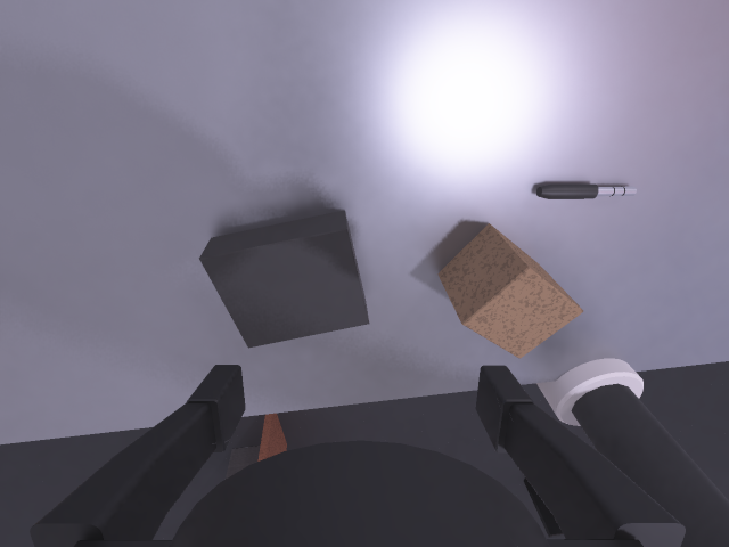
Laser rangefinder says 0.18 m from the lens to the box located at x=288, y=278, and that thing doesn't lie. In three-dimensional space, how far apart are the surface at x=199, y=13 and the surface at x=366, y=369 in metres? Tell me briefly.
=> 0.229 m
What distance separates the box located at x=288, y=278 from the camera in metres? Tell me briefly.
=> The depth is 0.18 m.
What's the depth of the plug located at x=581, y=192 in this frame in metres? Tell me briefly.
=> The depth is 0.184 m.
